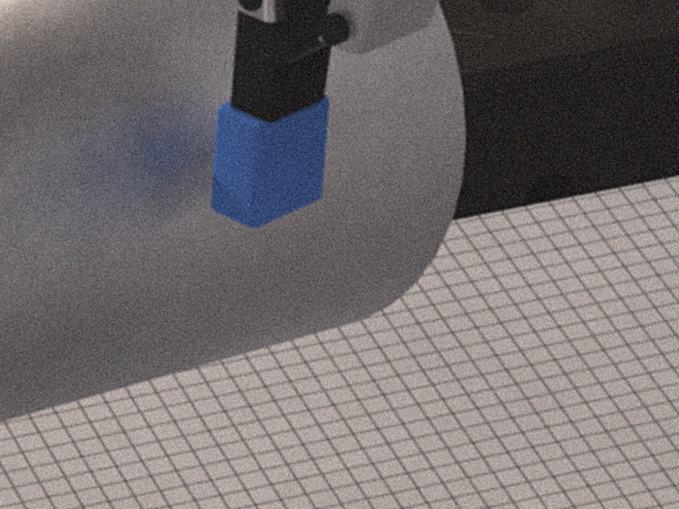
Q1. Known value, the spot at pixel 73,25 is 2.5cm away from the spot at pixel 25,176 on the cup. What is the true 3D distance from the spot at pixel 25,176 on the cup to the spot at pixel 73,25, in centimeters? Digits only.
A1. 2.5

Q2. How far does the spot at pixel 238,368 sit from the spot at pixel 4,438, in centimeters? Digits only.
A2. 9.8

